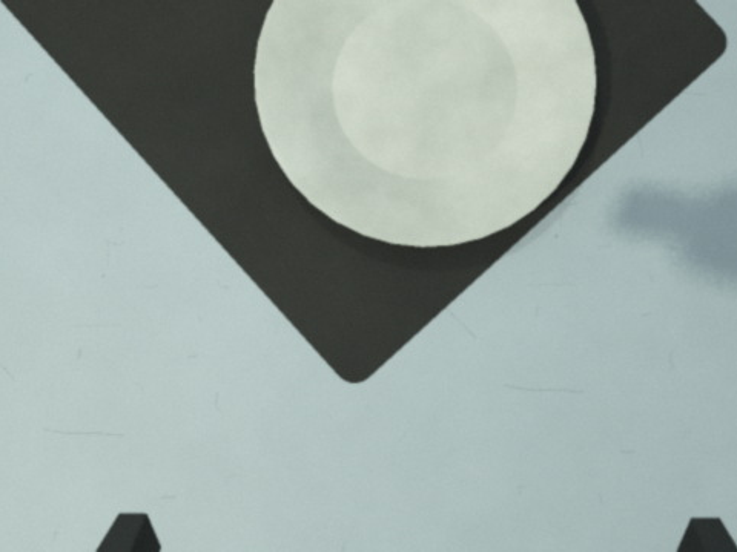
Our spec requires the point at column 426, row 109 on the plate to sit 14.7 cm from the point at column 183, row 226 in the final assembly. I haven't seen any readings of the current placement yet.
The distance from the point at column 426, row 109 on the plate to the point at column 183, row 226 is 16.1 cm.
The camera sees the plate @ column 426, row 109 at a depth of 35.2 cm.
